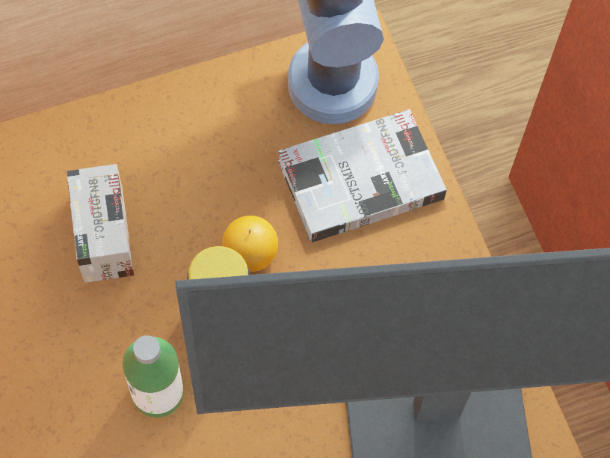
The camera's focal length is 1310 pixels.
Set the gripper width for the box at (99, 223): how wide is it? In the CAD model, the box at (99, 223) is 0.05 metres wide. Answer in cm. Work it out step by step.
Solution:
True size ≈ 5.0 cm (given)
So the width is 5.0 cm.
